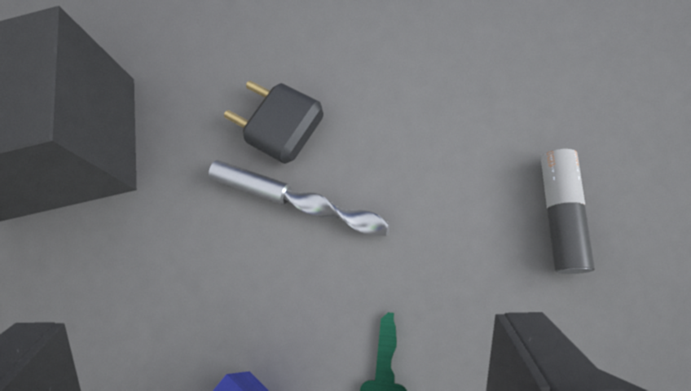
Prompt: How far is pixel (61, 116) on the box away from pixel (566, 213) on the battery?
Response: That's roughly 20.5 cm.

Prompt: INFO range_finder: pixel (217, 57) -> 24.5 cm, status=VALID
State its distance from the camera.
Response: The camera is 24.5 cm from pixel (217, 57).

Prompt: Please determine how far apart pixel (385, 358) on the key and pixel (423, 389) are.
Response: It comes to 1.9 cm.

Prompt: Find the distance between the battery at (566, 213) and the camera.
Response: Depth: 17.9 cm.

